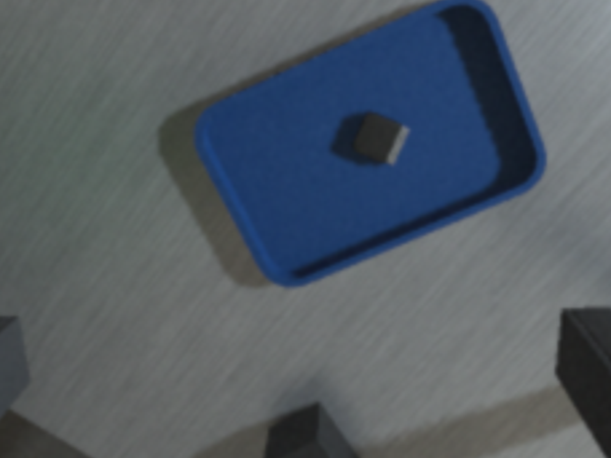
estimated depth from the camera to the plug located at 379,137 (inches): 15.1
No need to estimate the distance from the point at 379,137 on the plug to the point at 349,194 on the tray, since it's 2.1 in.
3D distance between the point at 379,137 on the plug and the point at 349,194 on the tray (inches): 2.1
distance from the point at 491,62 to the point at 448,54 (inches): 1.3
